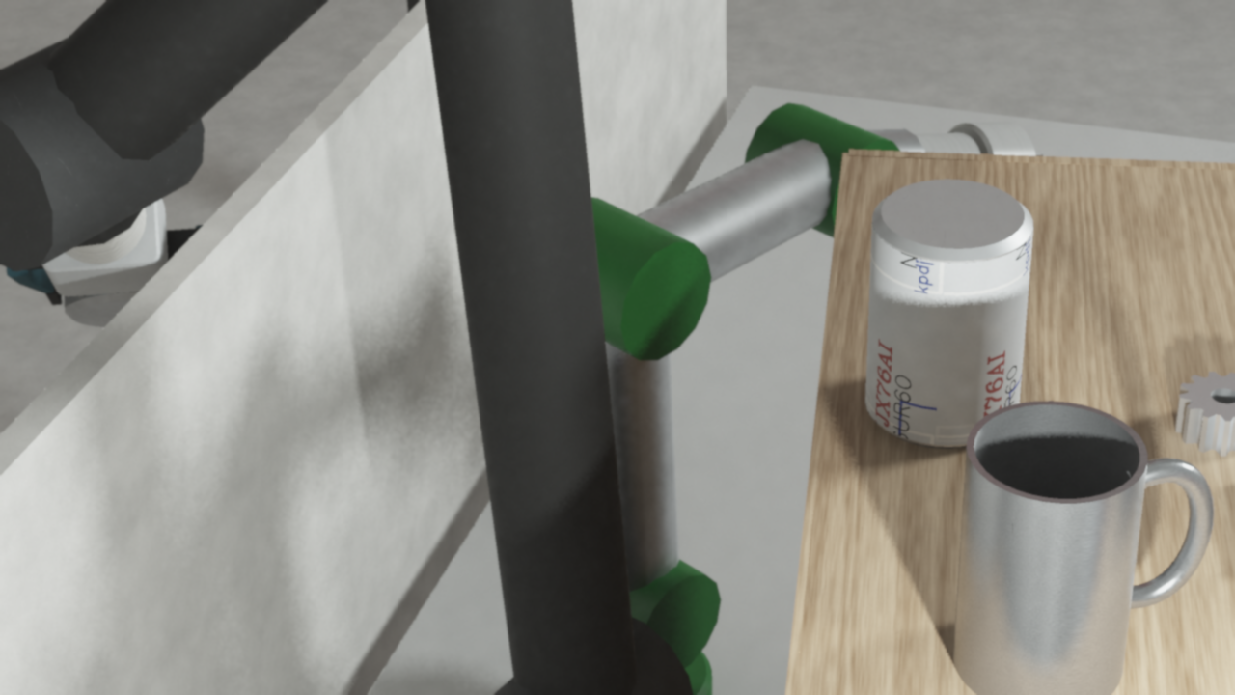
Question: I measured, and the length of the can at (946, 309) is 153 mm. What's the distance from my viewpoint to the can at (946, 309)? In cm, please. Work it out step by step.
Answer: Real size ≈ 15.3 cm (from the question)
Edges: (944, 448), (954, 179)
Apparent size = sqrt((954 - 944)^2 + (448 - 179)^2) = 269 px
Focal length ≈ 2280 px
Depth = focal length * real size / apparent size = 2280 * 15.3 / 269 = 129.7 cm
